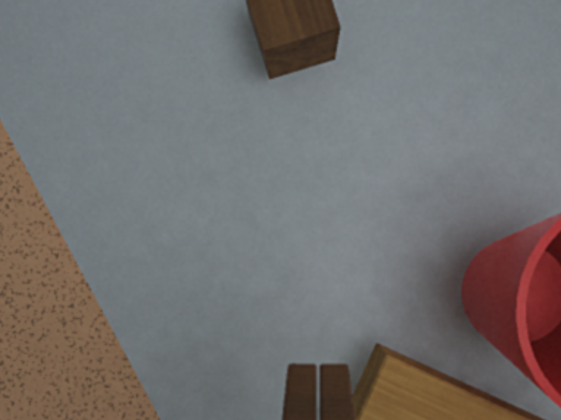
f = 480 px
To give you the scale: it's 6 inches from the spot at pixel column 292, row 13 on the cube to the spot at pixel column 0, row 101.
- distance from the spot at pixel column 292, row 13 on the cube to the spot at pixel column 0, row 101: 6 inches
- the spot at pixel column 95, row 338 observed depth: 9.5 inches
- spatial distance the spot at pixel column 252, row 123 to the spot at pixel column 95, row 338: 5.2 inches
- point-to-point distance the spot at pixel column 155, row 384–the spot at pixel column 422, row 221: 6.2 inches
